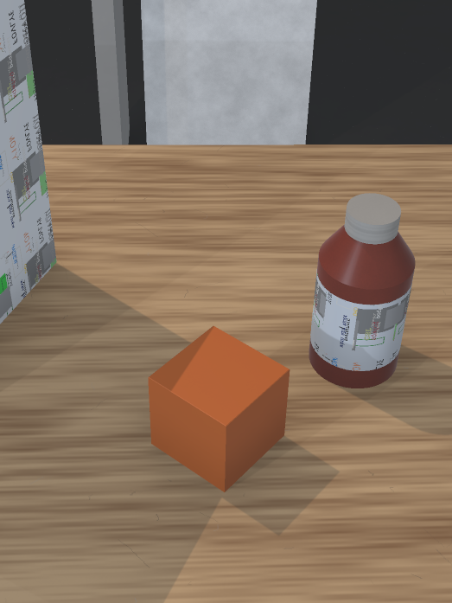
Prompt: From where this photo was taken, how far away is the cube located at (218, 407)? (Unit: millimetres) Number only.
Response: 514

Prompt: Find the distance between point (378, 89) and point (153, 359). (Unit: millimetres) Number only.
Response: 2086

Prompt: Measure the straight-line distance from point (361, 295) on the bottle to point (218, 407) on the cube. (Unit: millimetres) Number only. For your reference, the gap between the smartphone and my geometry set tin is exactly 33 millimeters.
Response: 106

